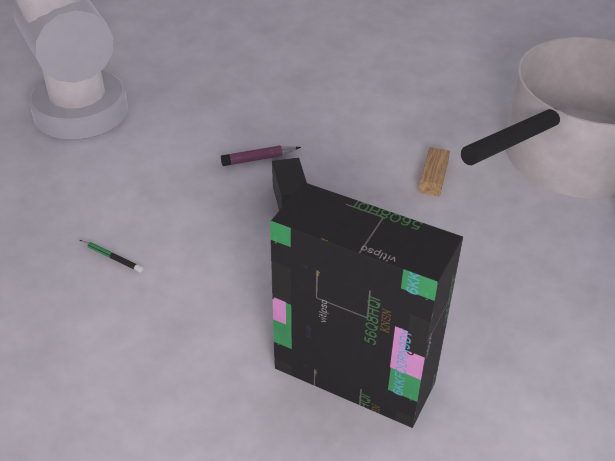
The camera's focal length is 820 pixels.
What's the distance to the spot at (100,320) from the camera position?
That's 876 mm.
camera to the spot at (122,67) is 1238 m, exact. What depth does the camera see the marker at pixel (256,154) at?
It's about 1068 mm away.
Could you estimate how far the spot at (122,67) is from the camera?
1238 m can't be right. It looks like about 1238 mm.
